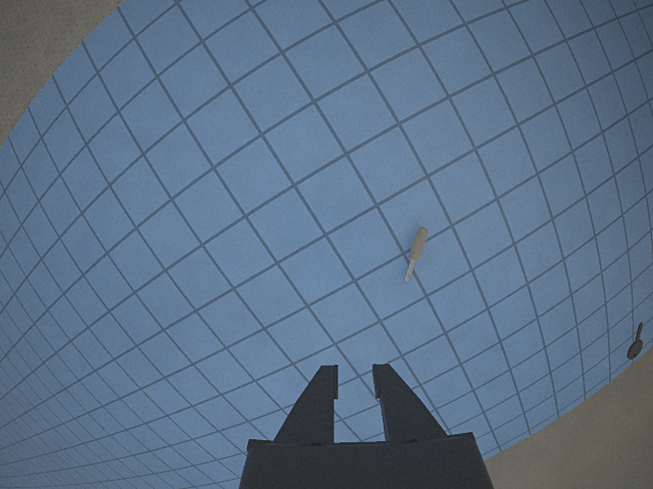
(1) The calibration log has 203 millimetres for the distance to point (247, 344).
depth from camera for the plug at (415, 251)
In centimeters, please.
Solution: The camera is 17.6 cm from the plug at (415, 251).
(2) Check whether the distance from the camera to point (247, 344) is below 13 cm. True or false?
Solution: false
